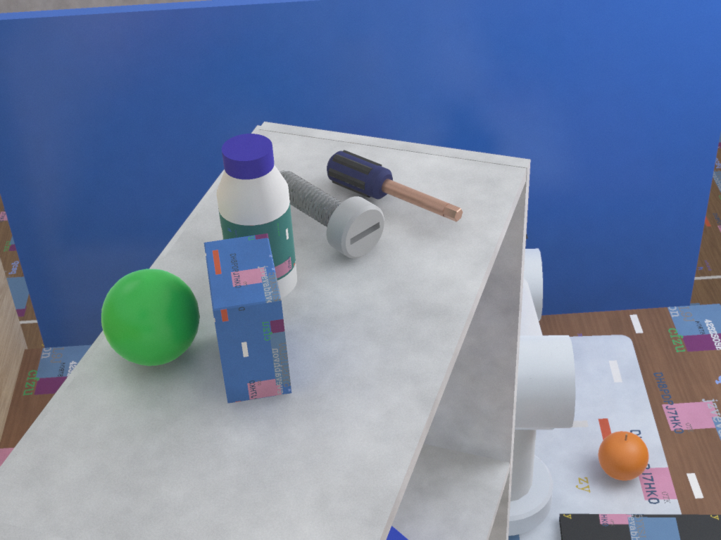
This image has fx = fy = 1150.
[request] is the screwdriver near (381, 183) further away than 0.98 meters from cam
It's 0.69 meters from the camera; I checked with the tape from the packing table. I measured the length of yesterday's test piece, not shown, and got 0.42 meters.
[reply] No.
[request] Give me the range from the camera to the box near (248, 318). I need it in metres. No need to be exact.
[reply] 0.54 meters.
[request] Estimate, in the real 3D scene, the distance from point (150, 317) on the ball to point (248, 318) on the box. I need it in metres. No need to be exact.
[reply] 0.06 meters.
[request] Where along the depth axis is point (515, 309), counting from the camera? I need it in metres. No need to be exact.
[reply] 0.79 meters.
